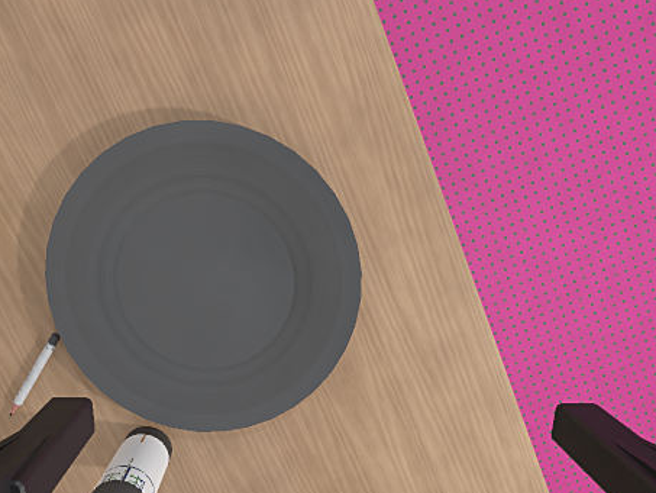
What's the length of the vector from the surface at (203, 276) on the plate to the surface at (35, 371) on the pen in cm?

About 17 centimeters

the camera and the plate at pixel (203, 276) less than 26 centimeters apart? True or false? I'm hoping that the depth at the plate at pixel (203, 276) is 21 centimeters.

False

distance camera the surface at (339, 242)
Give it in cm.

About 40 centimeters

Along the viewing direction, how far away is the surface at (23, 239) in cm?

About 38 centimeters

